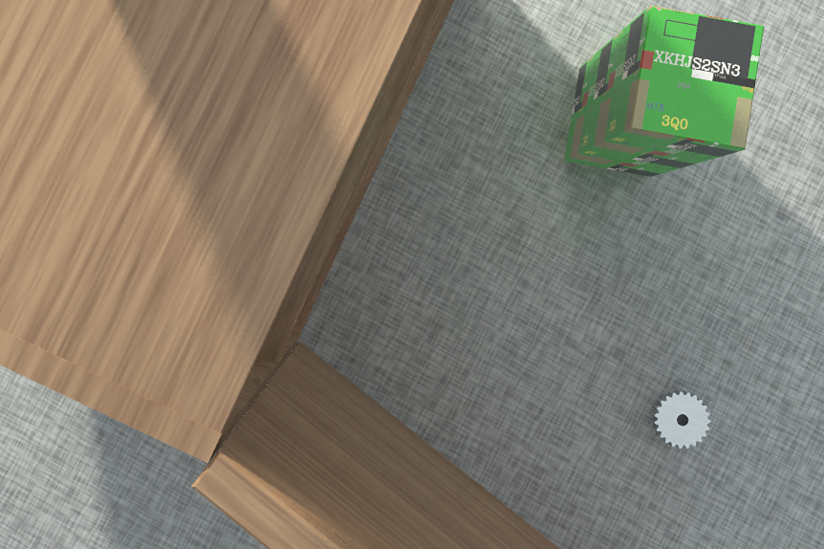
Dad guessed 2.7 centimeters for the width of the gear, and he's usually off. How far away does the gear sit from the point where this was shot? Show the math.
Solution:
Physical span ≈ 4.1 cm
Opposite edges: (654, 408), (707, 430)
Span in pixels = √((707 − 654)² + (430 − 408)²) = 57 px
Focal length ≈ 1090 px
Distance = focal length × physical span / span in pixels = 1090 × 4.1 / 57 = 78.4 cm
